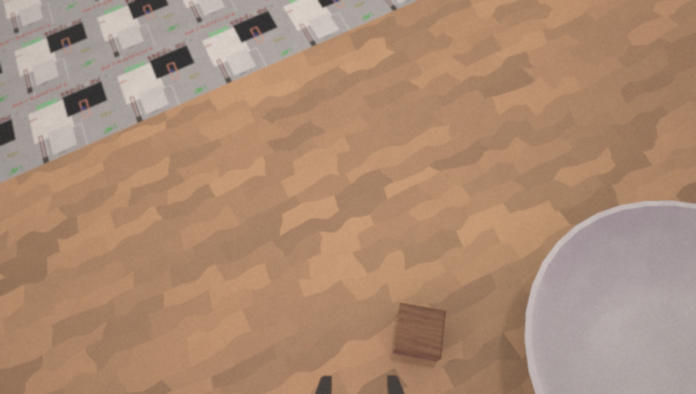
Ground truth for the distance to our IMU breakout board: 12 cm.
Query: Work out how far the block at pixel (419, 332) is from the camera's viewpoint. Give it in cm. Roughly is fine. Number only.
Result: 26
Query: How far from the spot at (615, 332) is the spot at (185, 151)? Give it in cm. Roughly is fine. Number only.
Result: 33
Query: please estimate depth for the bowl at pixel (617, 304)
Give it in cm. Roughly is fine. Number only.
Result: 28
